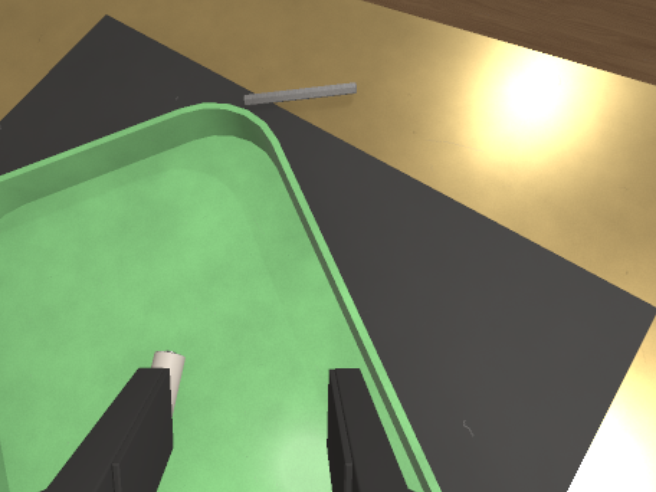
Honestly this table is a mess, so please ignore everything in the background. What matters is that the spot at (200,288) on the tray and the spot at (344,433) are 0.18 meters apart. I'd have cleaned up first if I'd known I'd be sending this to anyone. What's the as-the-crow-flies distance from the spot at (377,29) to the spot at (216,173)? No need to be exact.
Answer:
0.14 meters
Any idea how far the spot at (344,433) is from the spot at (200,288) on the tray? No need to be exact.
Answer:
0.18 meters
